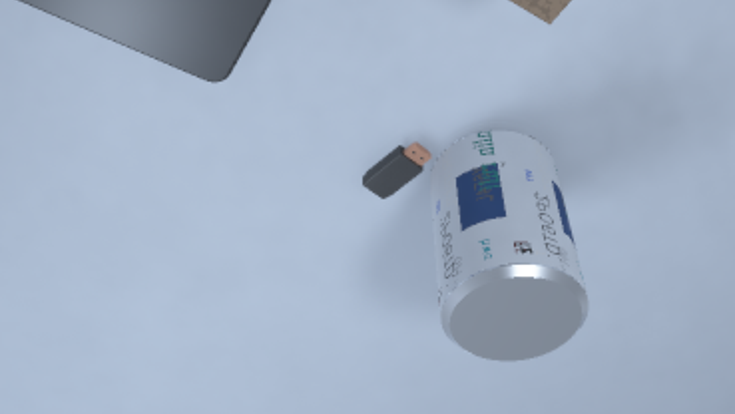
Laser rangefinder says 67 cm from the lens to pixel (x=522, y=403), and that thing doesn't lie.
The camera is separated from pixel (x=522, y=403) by 67 cm.
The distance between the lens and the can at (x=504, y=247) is 41.4 cm.
